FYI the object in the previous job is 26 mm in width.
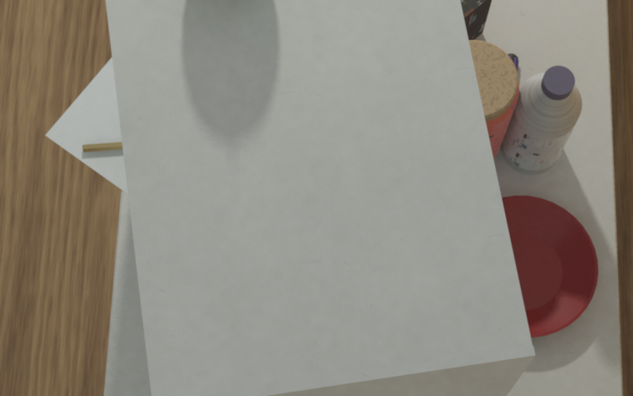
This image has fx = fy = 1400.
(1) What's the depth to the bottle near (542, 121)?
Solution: Approx. 1344 mm
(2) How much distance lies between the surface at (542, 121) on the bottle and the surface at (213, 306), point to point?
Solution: Approx. 492 mm
